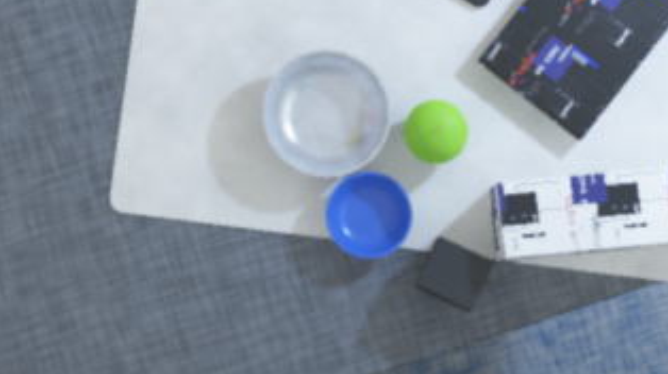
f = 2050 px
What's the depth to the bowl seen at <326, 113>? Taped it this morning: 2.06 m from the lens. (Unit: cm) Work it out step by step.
Depth = 206.0 cm (given)
No estimate is needed, so the answer is 206.0 cm.
